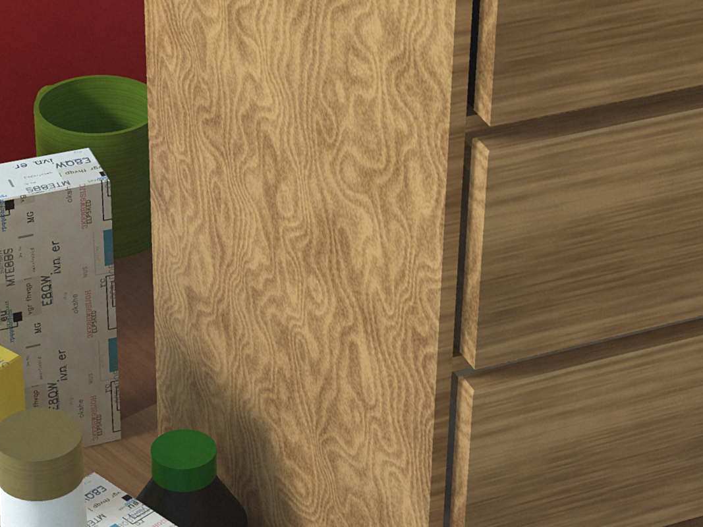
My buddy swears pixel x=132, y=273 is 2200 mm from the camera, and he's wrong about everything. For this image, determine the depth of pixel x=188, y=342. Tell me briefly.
That's 1081 mm.
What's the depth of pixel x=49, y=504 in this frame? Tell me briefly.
It's 748 mm away.
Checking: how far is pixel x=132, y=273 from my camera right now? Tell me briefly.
Pixel x=132, y=273 sits about 1388 mm away.
